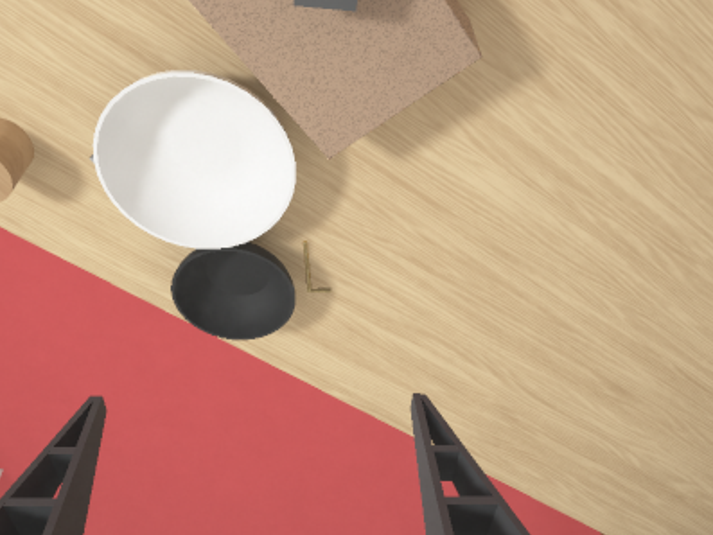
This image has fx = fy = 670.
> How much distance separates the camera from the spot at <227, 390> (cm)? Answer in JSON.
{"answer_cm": 186.4}
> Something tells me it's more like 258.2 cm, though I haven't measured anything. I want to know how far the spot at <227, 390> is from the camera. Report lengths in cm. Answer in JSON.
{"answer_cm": 186.4}
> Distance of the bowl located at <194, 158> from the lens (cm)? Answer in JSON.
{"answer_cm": 53.8}
